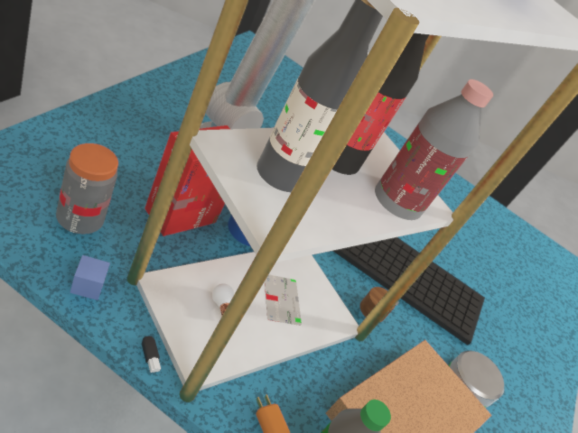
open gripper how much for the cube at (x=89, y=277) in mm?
35 mm
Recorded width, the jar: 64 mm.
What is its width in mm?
64 mm
